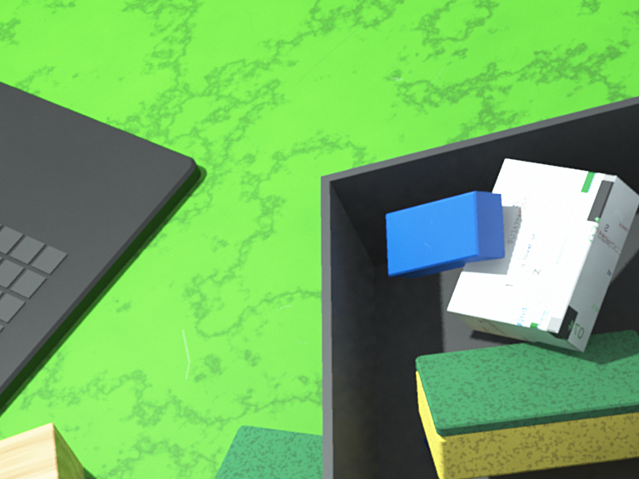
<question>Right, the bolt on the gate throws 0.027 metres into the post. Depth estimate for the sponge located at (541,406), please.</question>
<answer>1.34 metres</answer>
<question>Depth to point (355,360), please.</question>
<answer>1.44 metres</answer>
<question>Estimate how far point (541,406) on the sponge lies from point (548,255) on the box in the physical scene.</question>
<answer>0.09 metres</answer>
